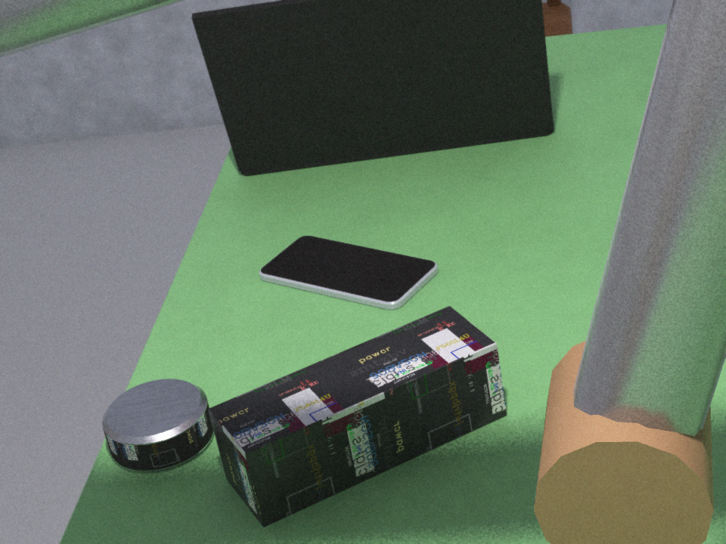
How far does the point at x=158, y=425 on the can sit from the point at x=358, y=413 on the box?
approx. 17.3 cm
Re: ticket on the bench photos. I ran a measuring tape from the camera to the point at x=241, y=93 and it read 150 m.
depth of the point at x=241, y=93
About 151.6 cm, going by the photo. Is 150 m a typo?
